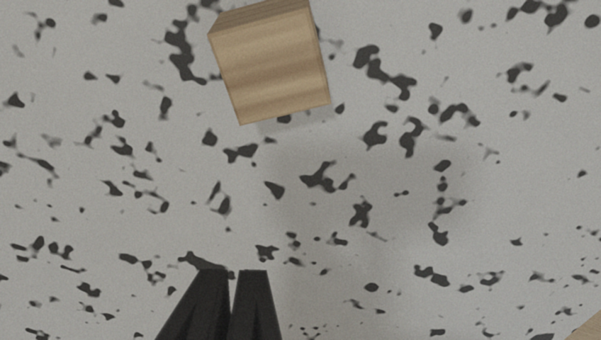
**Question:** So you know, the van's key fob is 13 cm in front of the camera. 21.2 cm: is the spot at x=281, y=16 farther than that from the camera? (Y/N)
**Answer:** N

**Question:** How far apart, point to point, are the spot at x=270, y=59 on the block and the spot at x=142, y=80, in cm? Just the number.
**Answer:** 5.5

